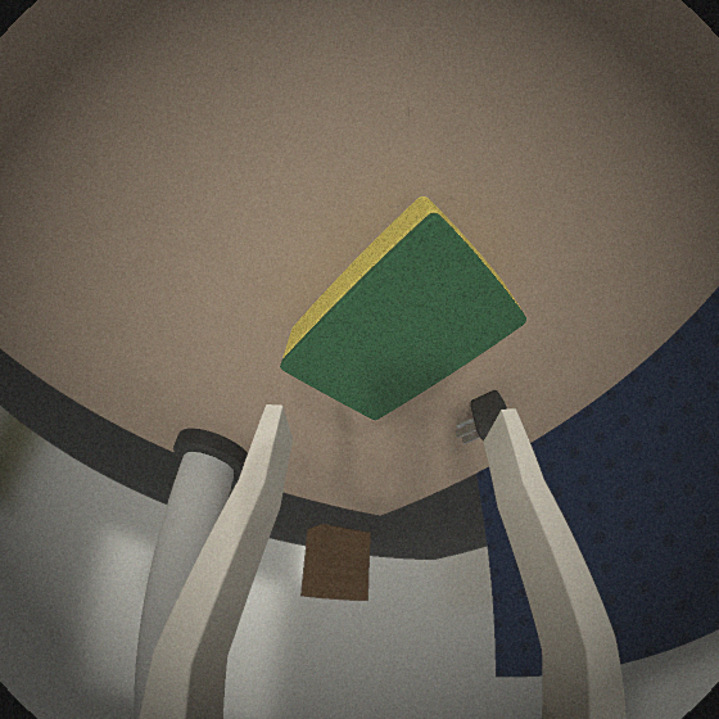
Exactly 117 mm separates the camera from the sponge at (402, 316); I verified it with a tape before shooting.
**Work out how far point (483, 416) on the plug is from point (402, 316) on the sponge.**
From point (483, 416) on the plug to point (402, 316) on the sponge it is 107 mm.

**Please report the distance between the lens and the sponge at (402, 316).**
In camera coordinates, the sponge at (402, 316) has a depth of 117 mm.

